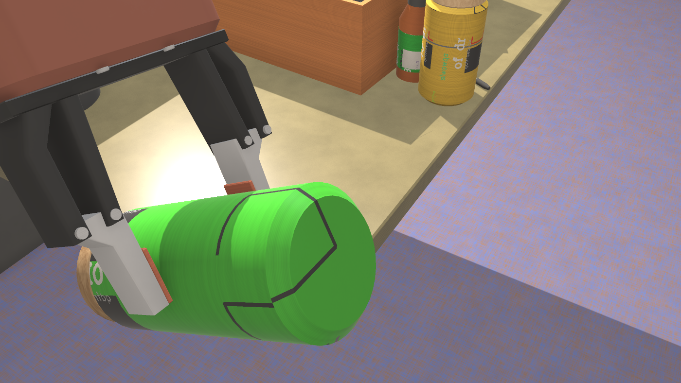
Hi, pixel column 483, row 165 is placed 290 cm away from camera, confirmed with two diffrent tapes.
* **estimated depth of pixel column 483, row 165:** 290 cm.
